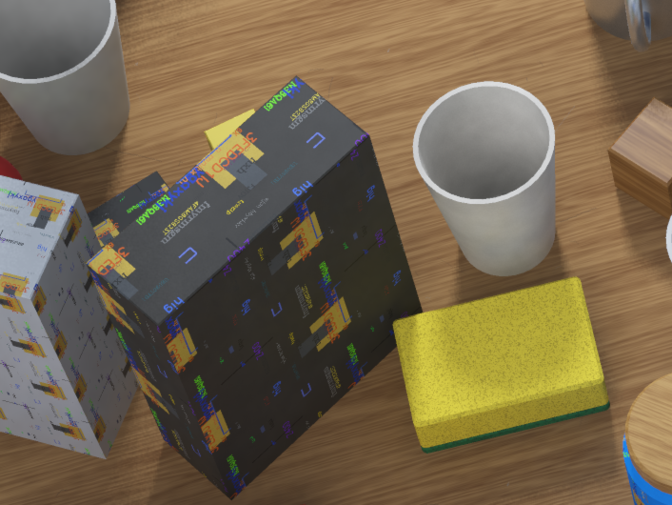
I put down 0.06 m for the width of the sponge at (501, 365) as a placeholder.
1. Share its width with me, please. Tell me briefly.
In reality, the sponge at (501, 365) is 0.08 m wide.
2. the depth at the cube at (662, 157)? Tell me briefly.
The distance between the lens and the cube at (662, 157) is 2.3 m.
